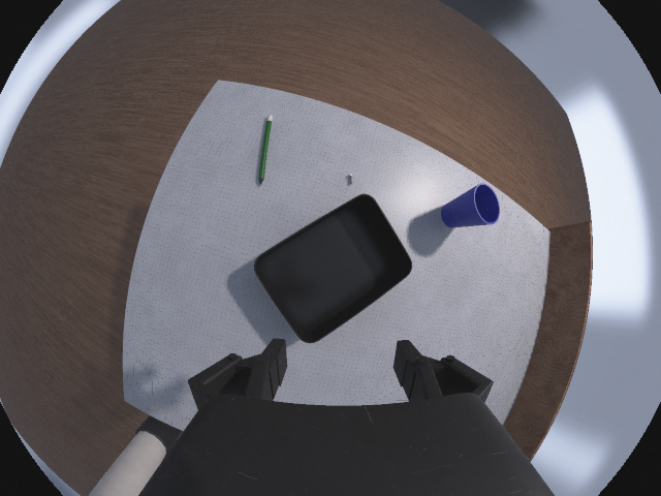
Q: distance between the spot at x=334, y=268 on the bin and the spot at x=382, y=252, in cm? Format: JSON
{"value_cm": 9.2}

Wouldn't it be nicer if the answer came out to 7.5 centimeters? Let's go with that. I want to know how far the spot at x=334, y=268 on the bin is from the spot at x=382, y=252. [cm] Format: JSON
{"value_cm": 9.2}

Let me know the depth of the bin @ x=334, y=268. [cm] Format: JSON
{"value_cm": 37.6}

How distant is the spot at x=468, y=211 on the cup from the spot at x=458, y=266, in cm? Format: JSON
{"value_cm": 13.9}

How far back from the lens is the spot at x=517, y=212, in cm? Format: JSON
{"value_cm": 49.6}

